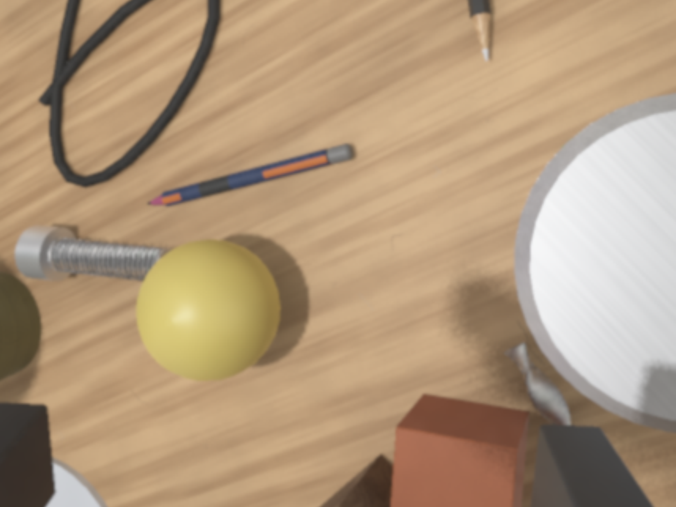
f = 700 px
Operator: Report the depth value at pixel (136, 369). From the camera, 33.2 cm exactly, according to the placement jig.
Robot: 33.2 cm
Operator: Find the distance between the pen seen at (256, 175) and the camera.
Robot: 29.3 cm
